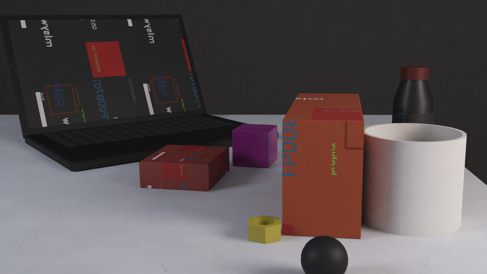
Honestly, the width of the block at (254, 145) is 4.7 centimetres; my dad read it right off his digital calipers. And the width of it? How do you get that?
True size = 4.7 cm (as stated)
Answer: 4.7 cm
